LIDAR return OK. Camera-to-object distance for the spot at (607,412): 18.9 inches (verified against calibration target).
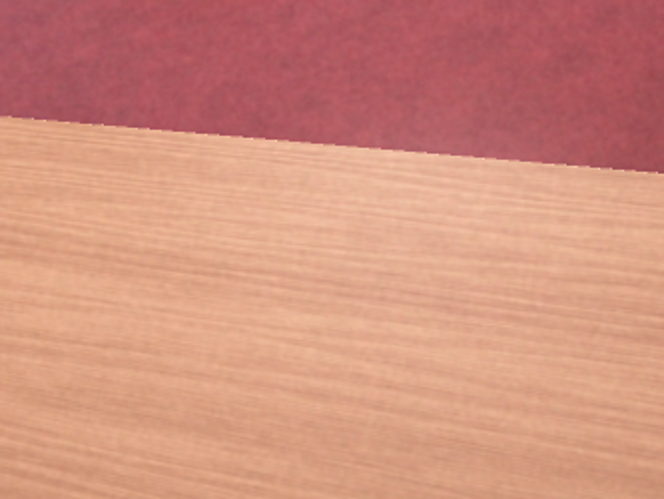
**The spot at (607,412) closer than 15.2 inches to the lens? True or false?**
False.

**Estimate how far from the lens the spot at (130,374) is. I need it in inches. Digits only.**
21

